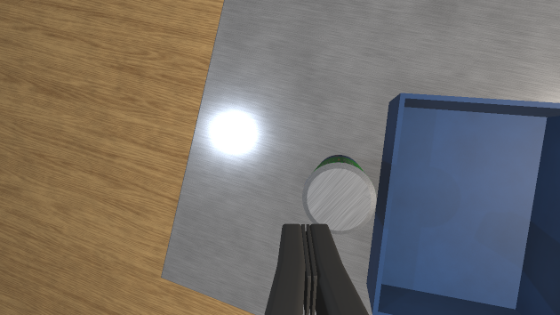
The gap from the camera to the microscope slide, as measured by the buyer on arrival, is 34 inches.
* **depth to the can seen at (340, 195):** 8 inches
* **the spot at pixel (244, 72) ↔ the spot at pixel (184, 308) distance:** 41 inches
